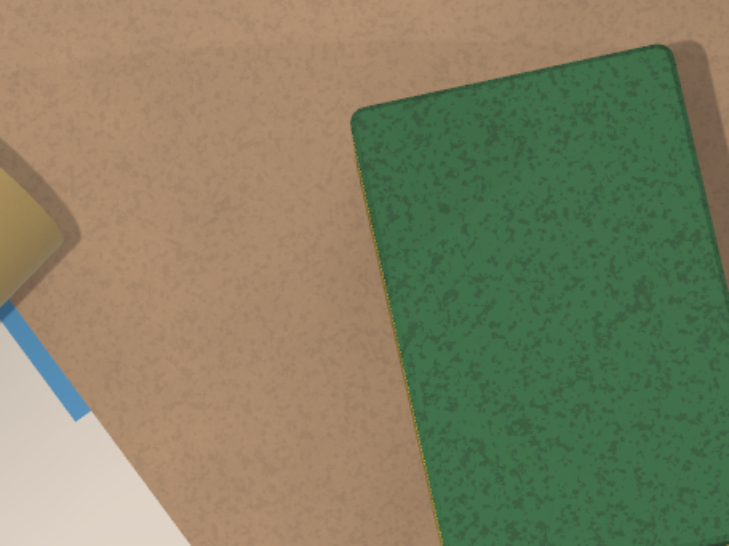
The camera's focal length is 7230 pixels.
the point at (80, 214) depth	1.26 m
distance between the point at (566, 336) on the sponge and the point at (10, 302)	0.1 m
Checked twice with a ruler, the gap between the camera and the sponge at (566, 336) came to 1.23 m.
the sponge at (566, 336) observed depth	1.23 m
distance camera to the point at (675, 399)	1.23 m
